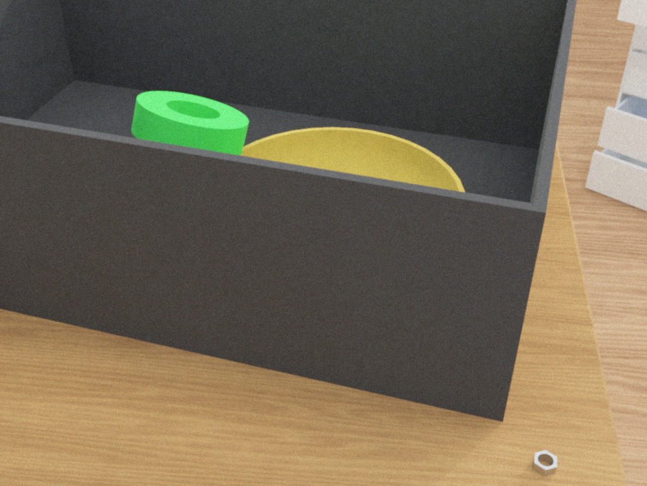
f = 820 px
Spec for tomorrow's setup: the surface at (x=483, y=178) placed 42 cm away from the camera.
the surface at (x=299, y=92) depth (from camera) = 60.9 cm
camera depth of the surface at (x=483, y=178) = 55 cm
